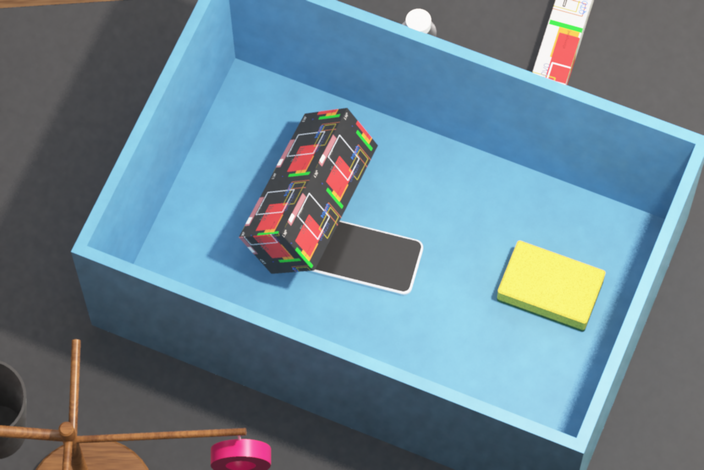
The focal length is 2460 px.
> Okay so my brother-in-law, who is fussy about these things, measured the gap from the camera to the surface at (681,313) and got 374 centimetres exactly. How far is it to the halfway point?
187 centimetres.
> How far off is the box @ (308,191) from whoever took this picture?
~367 centimetres.
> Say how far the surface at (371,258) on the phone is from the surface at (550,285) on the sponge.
~28 centimetres.
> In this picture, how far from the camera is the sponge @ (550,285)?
~371 centimetres.
